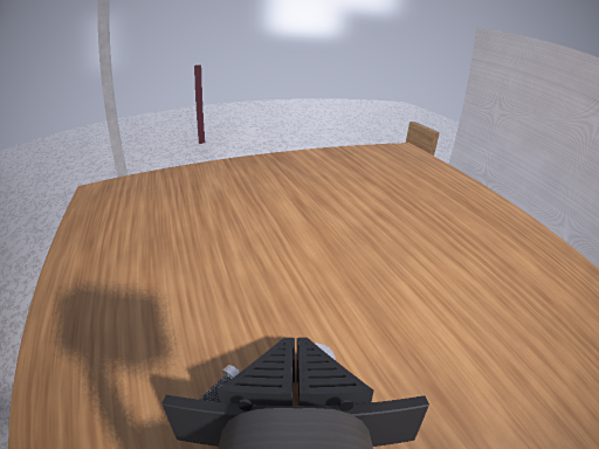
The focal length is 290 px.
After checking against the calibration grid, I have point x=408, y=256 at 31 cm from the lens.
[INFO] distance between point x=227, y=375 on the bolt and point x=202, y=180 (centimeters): 33
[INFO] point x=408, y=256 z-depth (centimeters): 31
